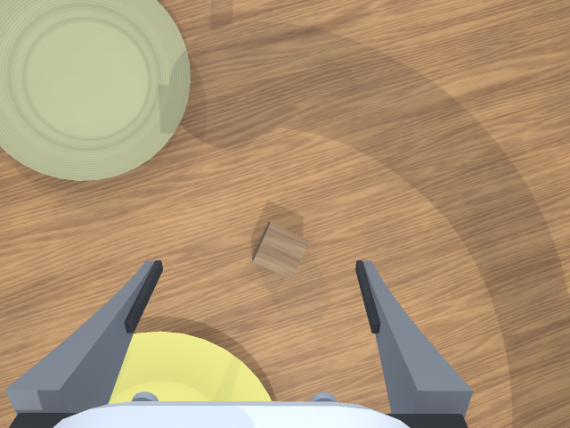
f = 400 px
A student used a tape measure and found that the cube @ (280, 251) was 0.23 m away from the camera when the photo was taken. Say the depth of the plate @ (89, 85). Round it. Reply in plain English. Depth: 0.24 m.
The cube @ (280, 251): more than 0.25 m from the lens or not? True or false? false
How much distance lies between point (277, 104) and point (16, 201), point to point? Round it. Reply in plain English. 0.17 m
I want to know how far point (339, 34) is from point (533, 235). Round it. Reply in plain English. 0.19 m
